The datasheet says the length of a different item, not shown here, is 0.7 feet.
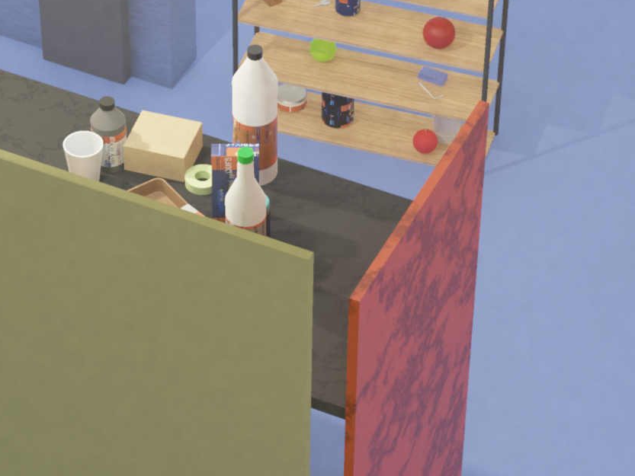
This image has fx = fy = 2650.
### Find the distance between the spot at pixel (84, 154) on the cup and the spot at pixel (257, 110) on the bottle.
About 1.2 feet.

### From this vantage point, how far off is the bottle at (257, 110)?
About 16.8 feet.

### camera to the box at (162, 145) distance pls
About 17.2 feet.

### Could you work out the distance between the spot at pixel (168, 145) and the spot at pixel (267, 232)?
About 1 foot.

